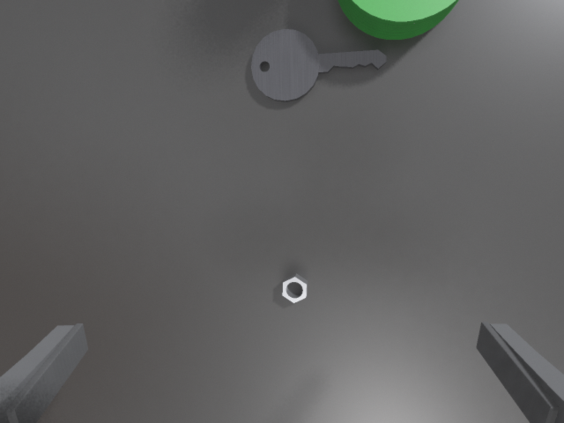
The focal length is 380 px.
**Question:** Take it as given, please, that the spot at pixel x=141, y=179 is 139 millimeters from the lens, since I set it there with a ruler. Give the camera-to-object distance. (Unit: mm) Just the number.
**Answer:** 139

